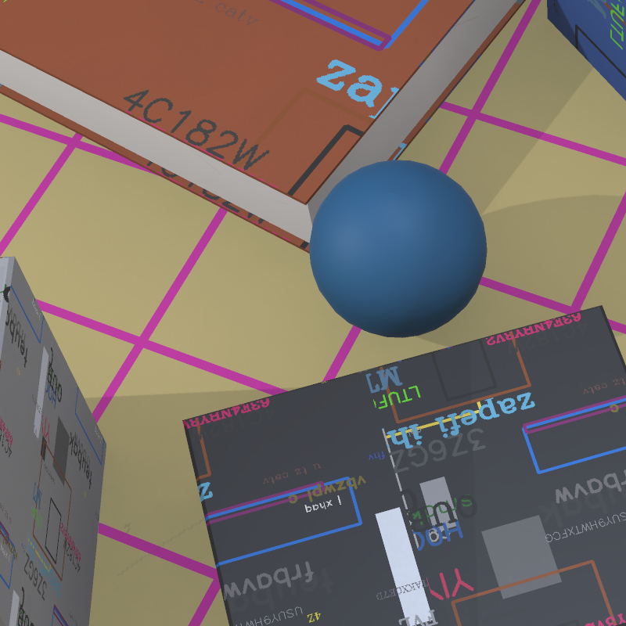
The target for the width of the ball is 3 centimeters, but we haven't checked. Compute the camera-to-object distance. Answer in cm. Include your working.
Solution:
Real size ≈ 3.9 cm
Endpoints: (327, 196), (468, 302)
Size in pixels = √((468 − 327)² + (302 − 196)²) = 176 px
Focal length ≈ 1740 px
Depth = focal length × real size ÷ size in pixels = 1740 × 3.9 ÷ 176 = 38.6 cm
